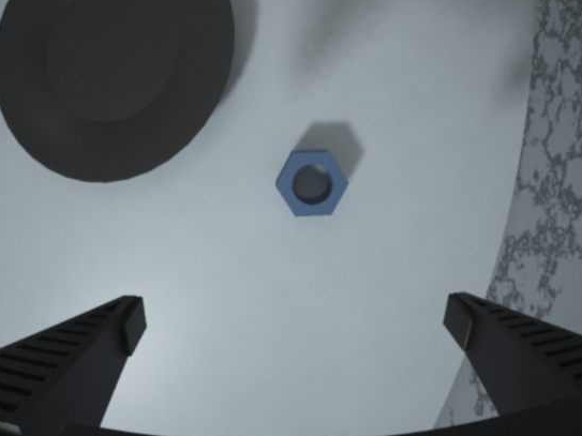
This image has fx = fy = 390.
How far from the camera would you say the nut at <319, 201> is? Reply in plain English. Roughly 200 millimeters.
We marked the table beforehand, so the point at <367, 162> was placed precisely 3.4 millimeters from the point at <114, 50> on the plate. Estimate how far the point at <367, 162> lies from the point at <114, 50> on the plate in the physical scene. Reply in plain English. 3.4 millimeters can't be right. It looks like about 152 millimeters.
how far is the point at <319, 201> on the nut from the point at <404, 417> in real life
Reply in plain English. Just about 181 millimeters.
